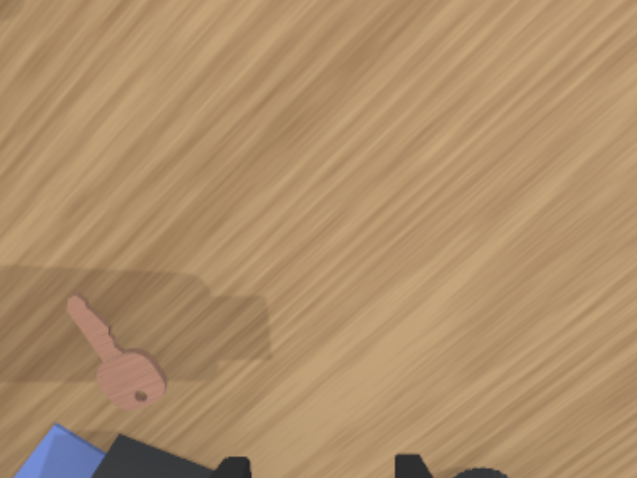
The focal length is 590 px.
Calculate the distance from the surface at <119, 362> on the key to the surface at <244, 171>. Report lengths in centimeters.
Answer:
roughly 7.2 cm
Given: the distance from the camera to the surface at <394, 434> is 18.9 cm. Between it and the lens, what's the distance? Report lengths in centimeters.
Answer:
Based on your figure, 18.9 cm.
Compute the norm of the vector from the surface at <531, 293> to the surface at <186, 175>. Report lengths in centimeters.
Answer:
It comes to 10.5 cm.
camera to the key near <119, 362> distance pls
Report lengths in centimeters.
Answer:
It's 18.6 cm away.
